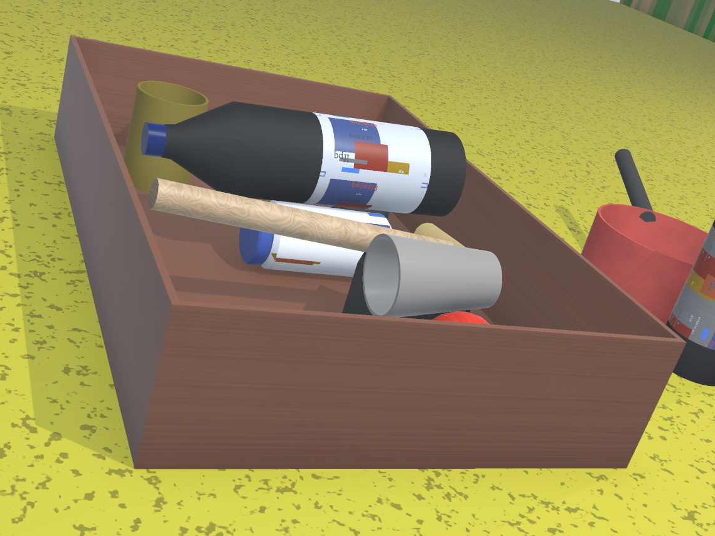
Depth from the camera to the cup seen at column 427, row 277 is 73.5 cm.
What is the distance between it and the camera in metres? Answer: 0.735 meters
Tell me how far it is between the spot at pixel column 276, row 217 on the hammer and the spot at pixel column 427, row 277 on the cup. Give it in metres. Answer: Approximately 0.136 meters
